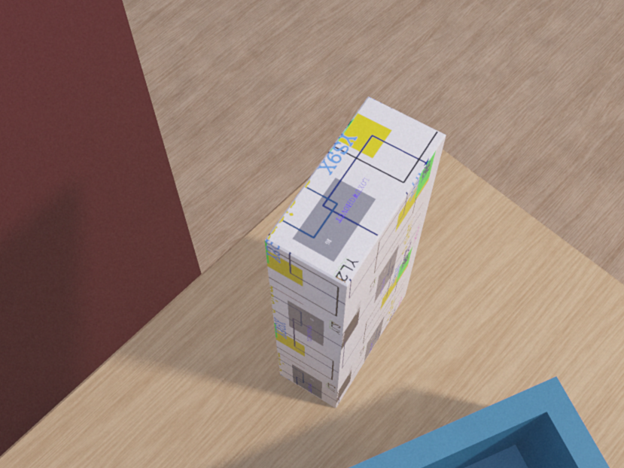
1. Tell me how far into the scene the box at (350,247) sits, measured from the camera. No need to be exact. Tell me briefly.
33 cm or so.
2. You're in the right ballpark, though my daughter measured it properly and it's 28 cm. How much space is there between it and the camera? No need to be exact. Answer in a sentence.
The camera is 28 cm from the box at (350,247).
